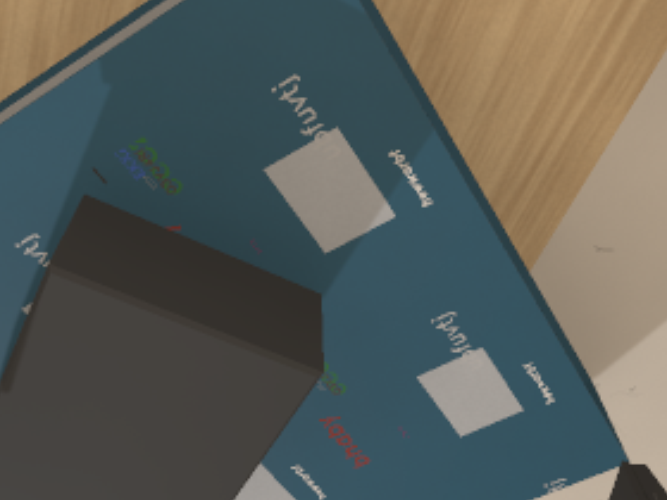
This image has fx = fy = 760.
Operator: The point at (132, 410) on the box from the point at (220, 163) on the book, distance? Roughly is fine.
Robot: 4 cm
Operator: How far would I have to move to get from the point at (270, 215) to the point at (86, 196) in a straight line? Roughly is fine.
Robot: 3 cm
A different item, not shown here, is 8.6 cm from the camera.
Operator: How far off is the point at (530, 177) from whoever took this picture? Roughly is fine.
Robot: 15 cm
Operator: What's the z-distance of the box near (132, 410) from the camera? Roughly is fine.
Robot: 12 cm
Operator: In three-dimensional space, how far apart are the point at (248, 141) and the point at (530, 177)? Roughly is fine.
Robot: 6 cm
